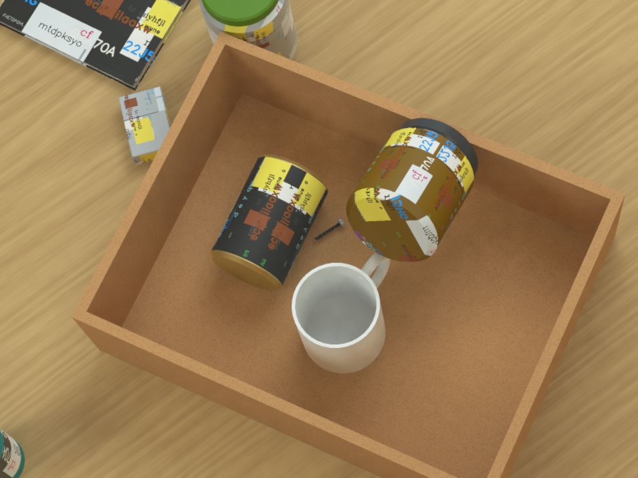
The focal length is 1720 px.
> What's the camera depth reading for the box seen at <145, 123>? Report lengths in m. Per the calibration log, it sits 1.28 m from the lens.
1.28
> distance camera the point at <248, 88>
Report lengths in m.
1.28
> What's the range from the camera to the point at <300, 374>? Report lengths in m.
1.22
